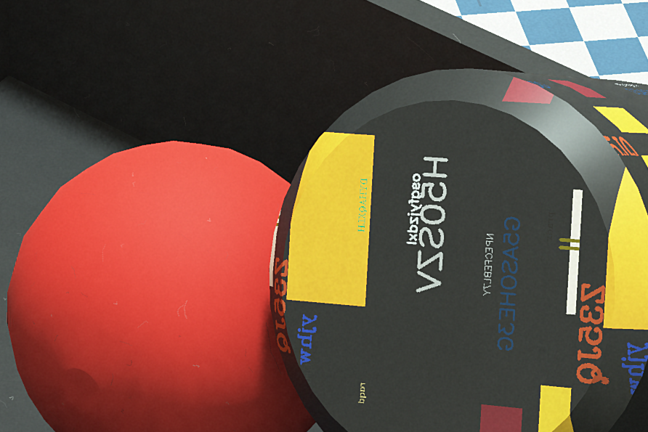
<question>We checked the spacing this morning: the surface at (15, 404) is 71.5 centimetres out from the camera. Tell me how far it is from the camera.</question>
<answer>71.5 centimetres from the camera.</answer>
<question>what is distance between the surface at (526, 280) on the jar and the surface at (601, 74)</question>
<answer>Straight line: 25.4 centimetres.</answer>
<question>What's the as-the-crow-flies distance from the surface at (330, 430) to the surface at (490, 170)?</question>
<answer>6 centimetres</answer>
